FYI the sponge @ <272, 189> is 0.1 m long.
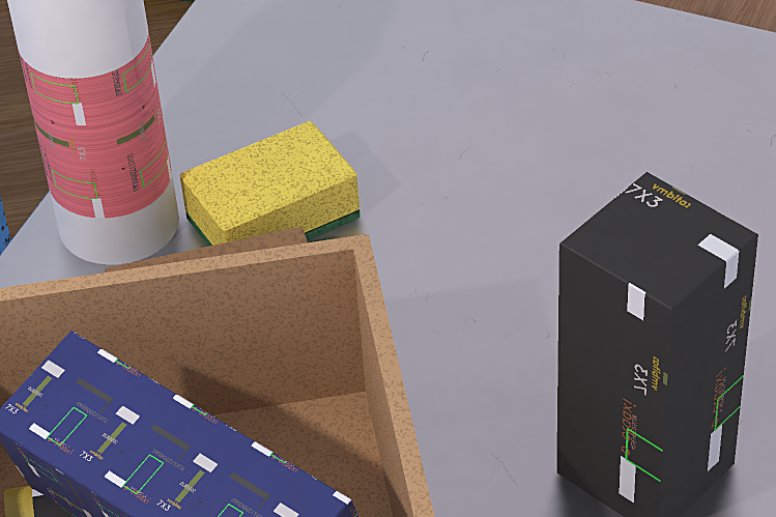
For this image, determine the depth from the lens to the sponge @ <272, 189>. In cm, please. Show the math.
Physical size ≈ 10.0 cm (given)
Opposite edges: (193, 226), (348, 164)
Size in the image = √((348 - 193)² + (226 - 164)²) = 167 px
Focal length ≈ 2190 px
Depth = focal length × physical size / size in the image = 2190 × 10.0 / 167 = 131.1 cm
